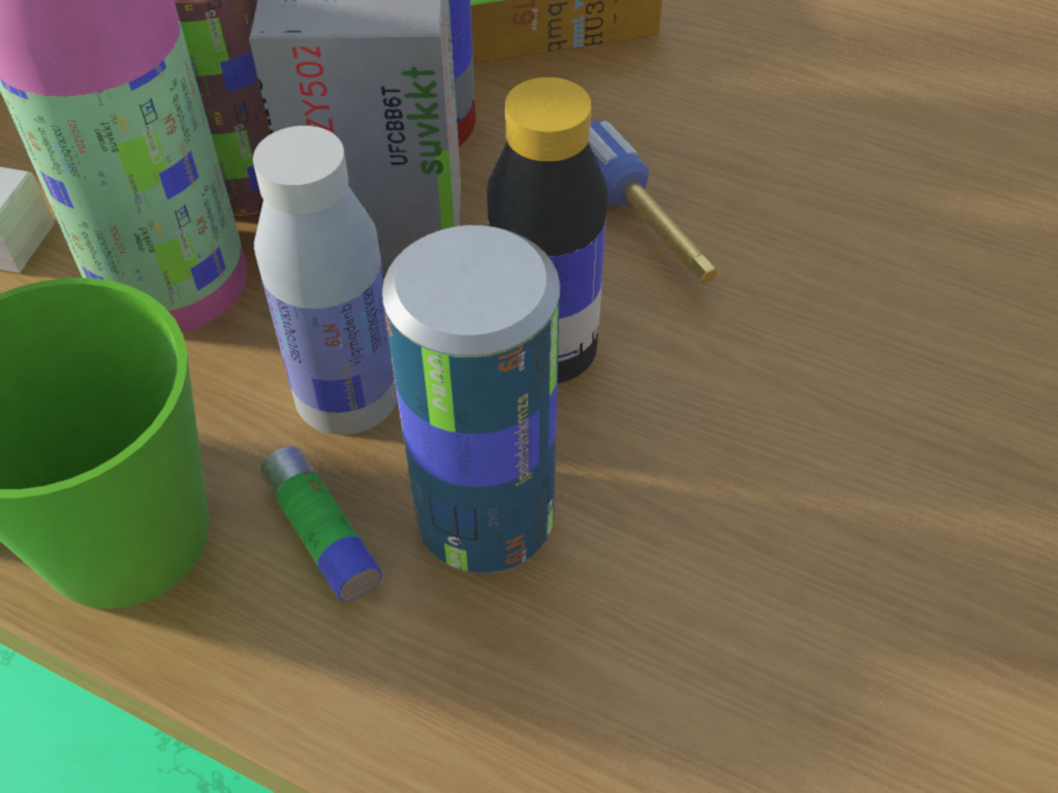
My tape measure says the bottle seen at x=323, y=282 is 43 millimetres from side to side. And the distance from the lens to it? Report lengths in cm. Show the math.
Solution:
True span ≈ 4.3 cm (your figure)
Edge pixels: (266, 294), (382, 265)
Span in pixels = √((382 - 266)² + (294 - 265)²) = 120 px
Focal length ≈ 1160 px
Distance = focal length × true span / span in pixels = 1160 × 4.3 / 120 = 41.6 cm
